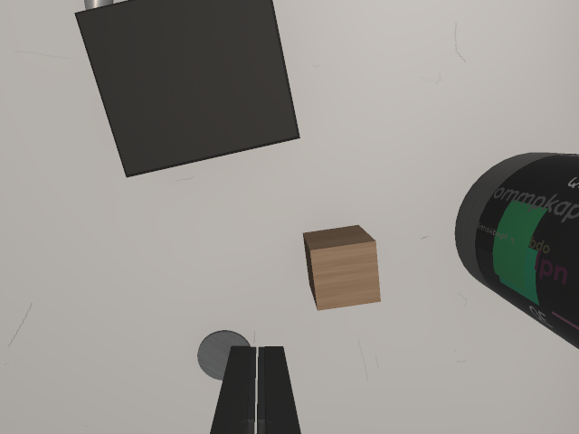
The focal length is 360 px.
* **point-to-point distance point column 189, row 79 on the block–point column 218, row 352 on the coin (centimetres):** 11
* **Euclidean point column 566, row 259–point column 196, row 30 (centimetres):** 12
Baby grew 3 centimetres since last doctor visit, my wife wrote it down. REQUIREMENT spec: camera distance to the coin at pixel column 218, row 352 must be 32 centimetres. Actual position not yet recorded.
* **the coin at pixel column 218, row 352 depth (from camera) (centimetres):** 16
